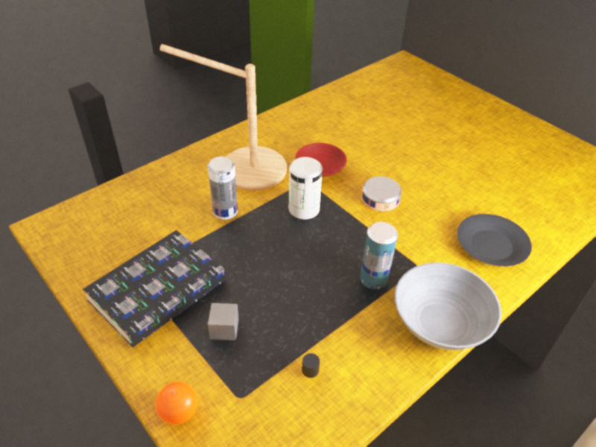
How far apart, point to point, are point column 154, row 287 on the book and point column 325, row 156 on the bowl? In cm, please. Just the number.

54

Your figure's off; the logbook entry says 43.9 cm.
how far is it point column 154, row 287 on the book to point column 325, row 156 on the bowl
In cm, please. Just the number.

43.9

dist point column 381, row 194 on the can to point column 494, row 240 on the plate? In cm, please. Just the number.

20.4

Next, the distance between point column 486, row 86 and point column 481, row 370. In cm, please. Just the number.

79.3

